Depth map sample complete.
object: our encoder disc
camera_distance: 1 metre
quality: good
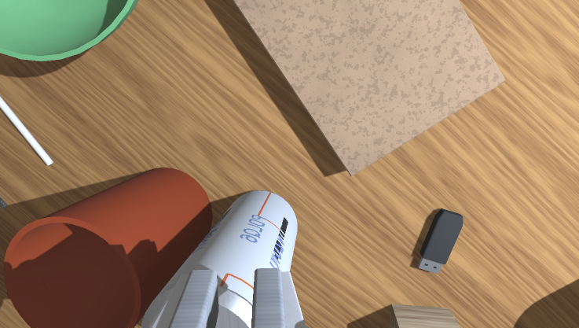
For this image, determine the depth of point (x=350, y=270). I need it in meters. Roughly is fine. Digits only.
0.26
